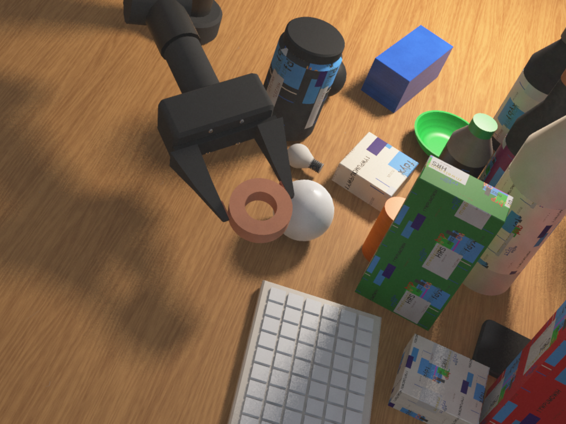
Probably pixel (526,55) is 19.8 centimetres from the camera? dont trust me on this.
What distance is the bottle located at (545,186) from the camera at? The bottle located at (545,186) sits about 88.1 centimetres away.
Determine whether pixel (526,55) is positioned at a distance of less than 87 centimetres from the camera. no
